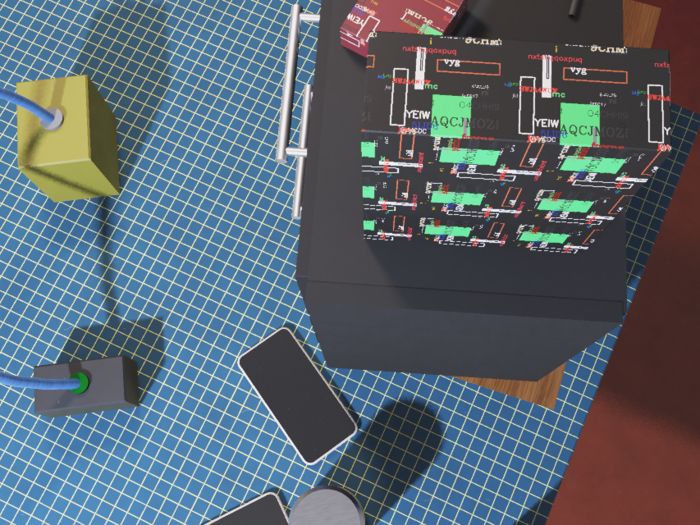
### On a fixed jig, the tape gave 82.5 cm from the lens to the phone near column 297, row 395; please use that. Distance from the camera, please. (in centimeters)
82.5

